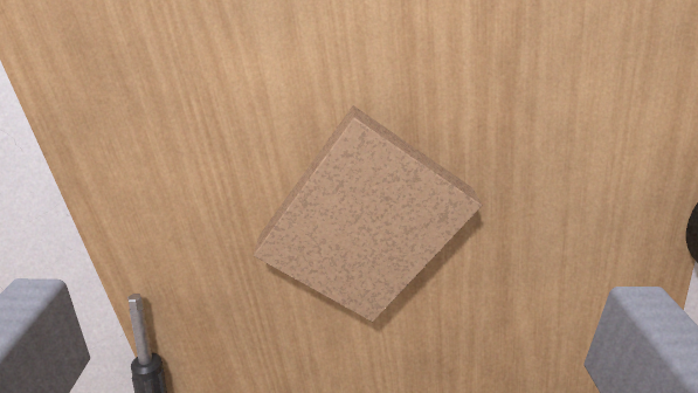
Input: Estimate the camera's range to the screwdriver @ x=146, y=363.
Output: 34.4 centimeters
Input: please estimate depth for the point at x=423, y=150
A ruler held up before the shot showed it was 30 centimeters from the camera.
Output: 30 centimeters
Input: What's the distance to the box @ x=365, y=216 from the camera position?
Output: 29 centimeters
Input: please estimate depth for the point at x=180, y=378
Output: 38.8 centimeters
